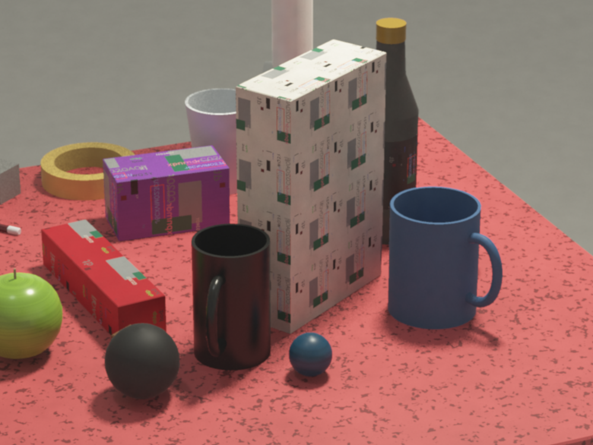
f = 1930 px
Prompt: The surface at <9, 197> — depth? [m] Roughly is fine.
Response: The depth is 2.1m.

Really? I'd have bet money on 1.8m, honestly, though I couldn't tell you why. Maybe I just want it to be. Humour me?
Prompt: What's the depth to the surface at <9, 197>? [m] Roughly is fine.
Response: The depth is 2.1m.

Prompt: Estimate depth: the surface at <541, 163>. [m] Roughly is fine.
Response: About 4m.

